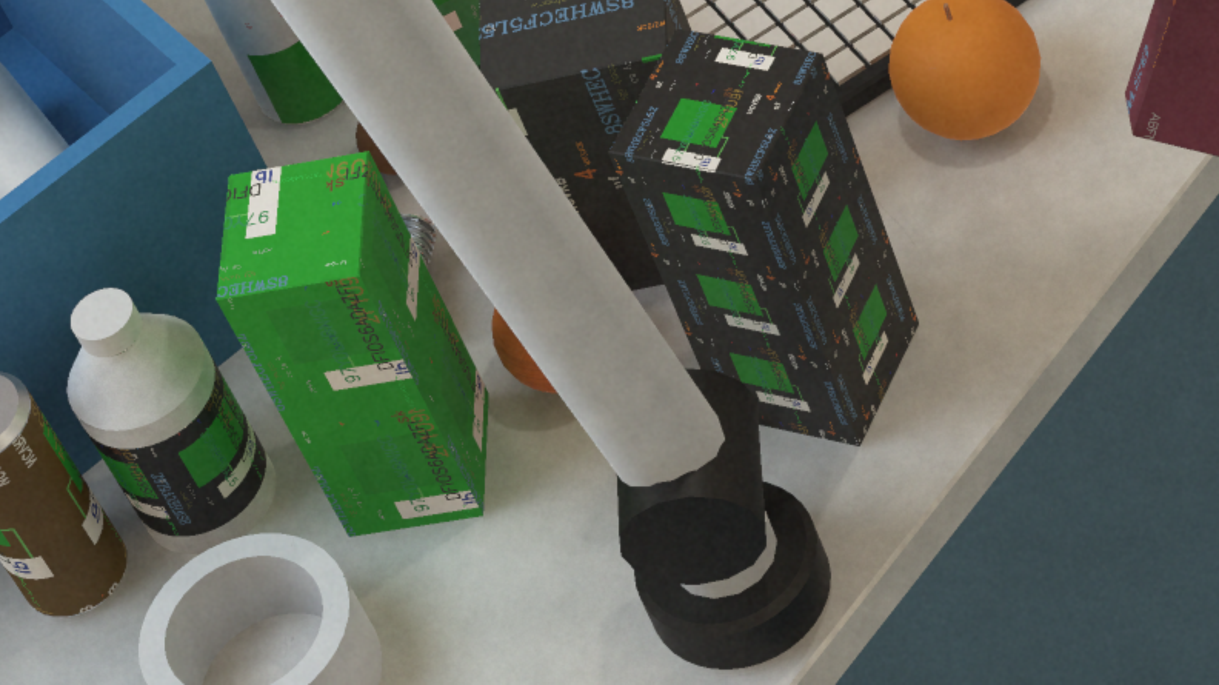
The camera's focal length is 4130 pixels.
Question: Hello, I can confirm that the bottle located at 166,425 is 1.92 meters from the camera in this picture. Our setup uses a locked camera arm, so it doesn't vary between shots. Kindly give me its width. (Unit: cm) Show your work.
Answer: Depth ≈ 192.0 cm (your figure)
Endpoints: (100, 455), (224, 380)
Size in the image = √((224 - 100)² + (455 - 380)²) = 145 px
Actual size = depth · size in the image / focal length = 192.0 · 145 / 4130 = 6.7 cm
